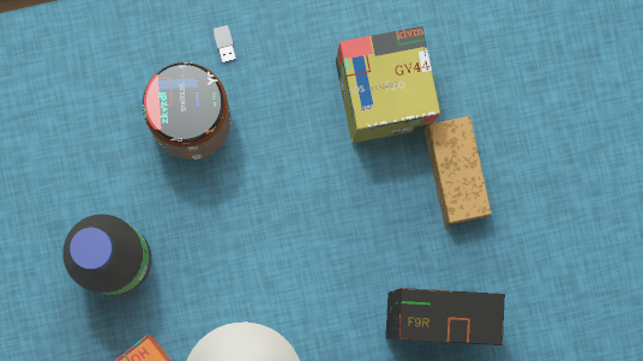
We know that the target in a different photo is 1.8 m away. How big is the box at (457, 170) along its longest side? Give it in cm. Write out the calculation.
Distance ≈ 164.8 cm
Opposite edges: (446, 120), (468, 220)
Size in pixels = sqrt((468 - 446)^2 + (220 - 120)^2) = 102 px
Focal length ≈ 2020 px
Real size = distance * size in pixels / focal length = 164.8 * 102 / 2020 = 8.3 cm
